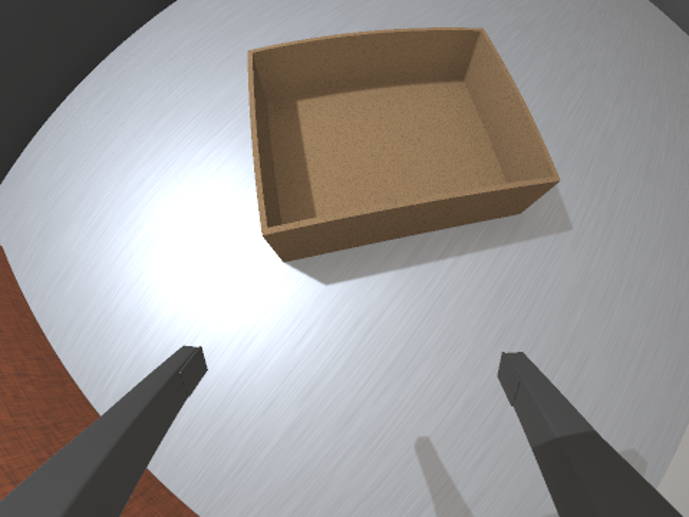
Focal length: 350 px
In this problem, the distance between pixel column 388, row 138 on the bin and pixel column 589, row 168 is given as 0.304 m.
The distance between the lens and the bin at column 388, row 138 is 0.417 m.
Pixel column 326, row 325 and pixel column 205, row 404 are 0.167 m apart.
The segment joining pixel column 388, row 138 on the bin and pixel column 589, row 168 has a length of 0.304 m.
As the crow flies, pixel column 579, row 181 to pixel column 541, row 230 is 0.112 m.
